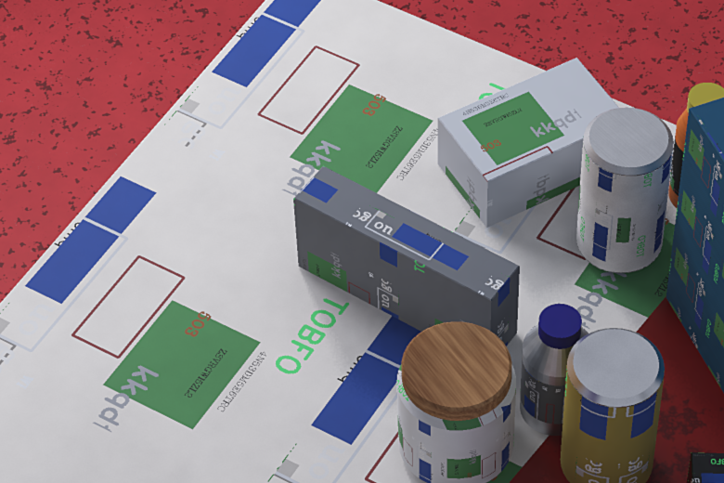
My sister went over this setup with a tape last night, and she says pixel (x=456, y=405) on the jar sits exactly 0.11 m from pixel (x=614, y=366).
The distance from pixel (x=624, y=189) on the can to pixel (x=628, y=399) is 0.2 m.
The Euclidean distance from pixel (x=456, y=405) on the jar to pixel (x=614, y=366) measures 0.11 m.
